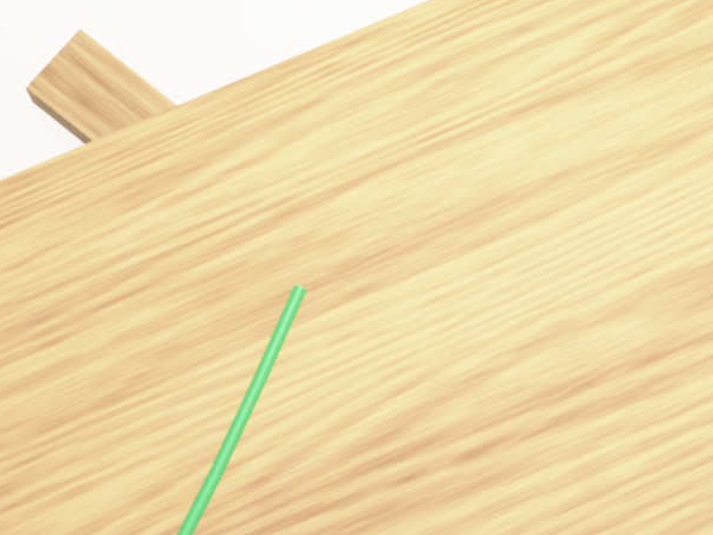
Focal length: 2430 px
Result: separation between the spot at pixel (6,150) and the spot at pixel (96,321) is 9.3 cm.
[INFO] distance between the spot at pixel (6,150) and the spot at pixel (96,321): 9.3 cm
